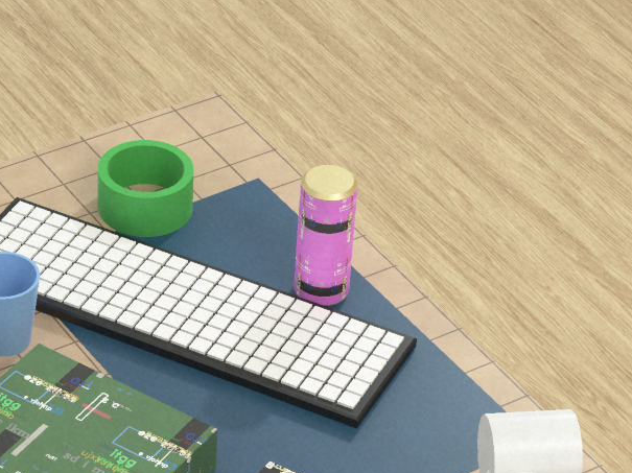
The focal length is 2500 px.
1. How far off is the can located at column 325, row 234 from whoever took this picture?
2.32 metres
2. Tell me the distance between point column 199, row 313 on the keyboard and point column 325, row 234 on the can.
0.14 metres
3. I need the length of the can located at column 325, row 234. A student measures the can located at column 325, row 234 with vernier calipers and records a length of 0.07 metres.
0.07 metres
